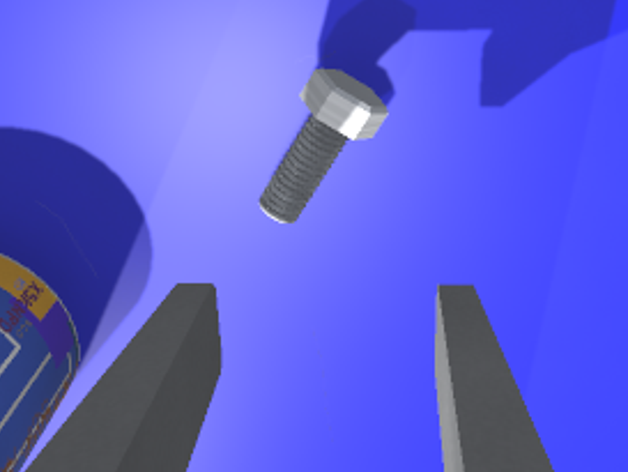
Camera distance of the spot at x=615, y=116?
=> 6.6 inches
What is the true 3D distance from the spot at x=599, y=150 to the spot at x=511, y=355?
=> 2.8 inches
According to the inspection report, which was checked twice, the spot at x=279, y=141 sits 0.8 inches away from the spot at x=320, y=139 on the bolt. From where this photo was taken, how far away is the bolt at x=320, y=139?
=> 6.5 inches
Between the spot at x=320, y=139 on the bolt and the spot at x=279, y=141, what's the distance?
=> 0.8 inches
